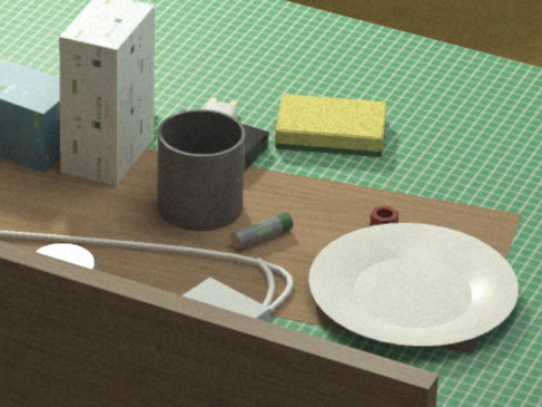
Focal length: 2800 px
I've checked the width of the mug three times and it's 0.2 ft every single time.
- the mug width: 0.2 ft
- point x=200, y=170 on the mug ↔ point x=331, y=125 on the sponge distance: 0.5 ft
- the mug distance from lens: 6.5 ft
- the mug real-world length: 0.3 ft
